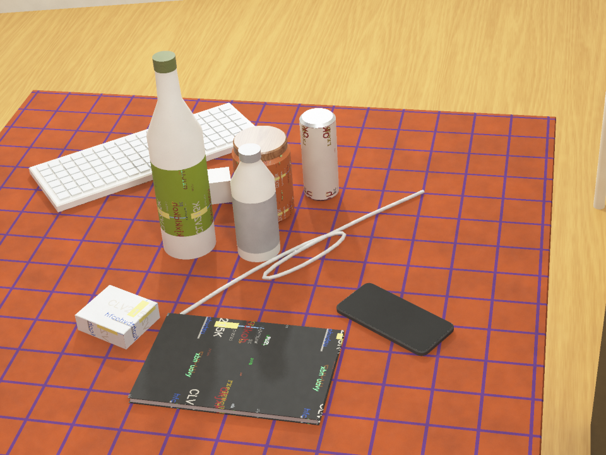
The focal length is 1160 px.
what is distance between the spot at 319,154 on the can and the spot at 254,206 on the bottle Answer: 17 cm
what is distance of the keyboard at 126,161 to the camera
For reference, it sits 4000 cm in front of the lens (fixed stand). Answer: It looks closer to 183 cm, so I'd double-check that 4000 cm.
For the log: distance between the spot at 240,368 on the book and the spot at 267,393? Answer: 6 cm
